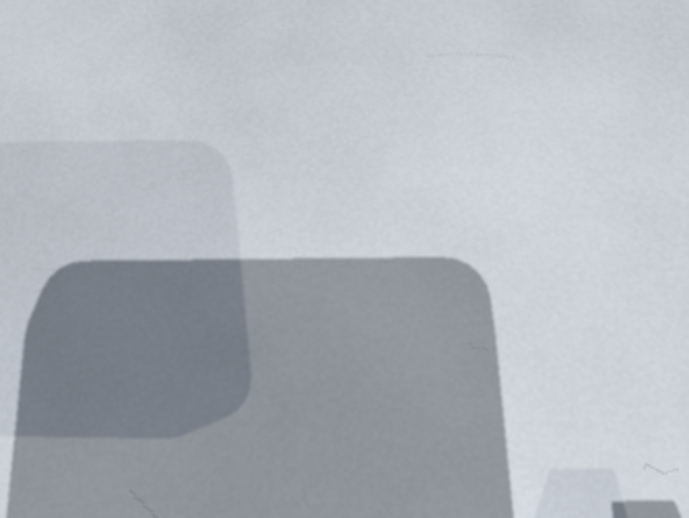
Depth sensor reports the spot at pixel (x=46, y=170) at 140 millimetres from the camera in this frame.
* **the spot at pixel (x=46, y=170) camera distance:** 140 millimetres
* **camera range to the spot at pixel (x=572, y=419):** 124 millimetres
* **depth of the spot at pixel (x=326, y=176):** 138 millimetres
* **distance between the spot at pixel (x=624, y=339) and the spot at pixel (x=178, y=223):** 66 millimetres
